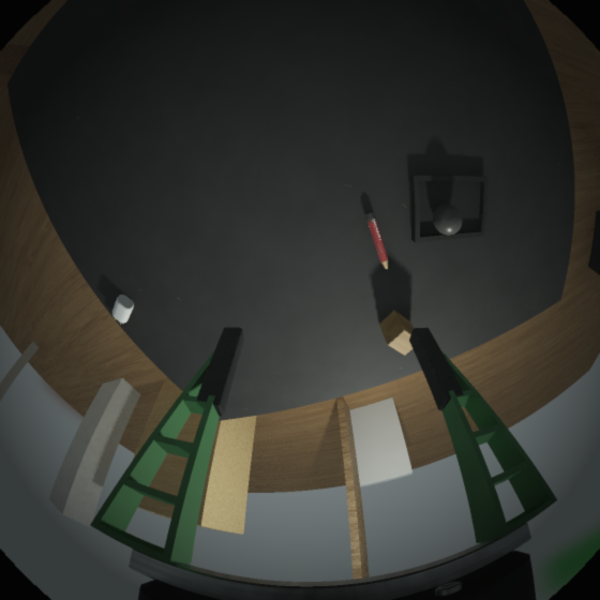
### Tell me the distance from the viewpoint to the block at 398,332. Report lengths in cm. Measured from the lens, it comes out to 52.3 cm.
52.3 cm

